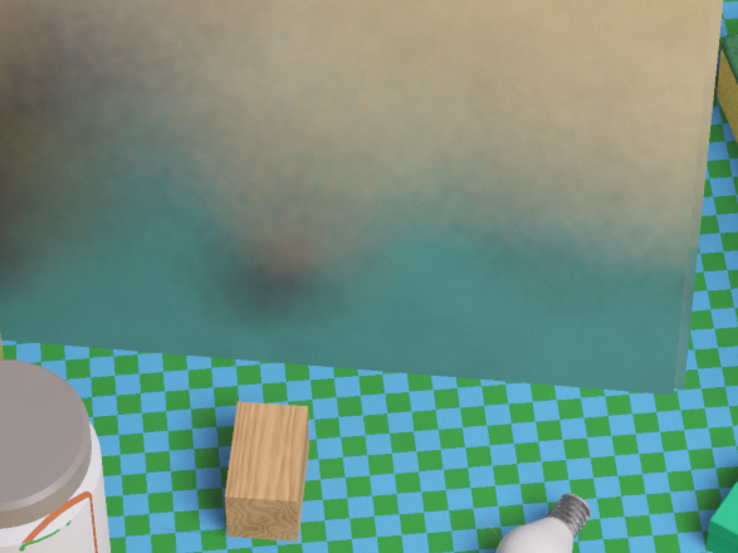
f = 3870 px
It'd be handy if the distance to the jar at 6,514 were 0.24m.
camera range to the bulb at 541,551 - 1.45m
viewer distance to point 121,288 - 1.51m
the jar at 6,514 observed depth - 1.37m
